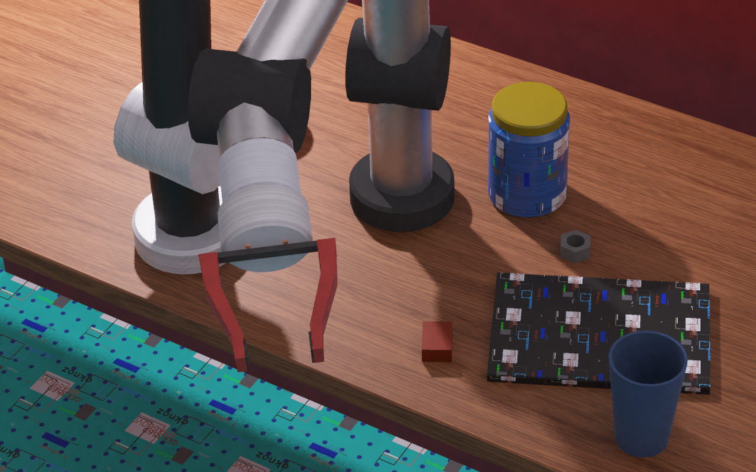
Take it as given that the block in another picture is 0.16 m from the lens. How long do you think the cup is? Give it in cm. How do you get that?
Distance ≈ 210.2 cm
Endpoints: (646, 331), (655, 455)
Apparent size = √((655 - 646)² + (455 - 331)²) = 124 px
Focal length ≈ 2130 px
Physical size = distance · apparent size / focal length = 210.2 · 124 / 2130 = 12.2 cm
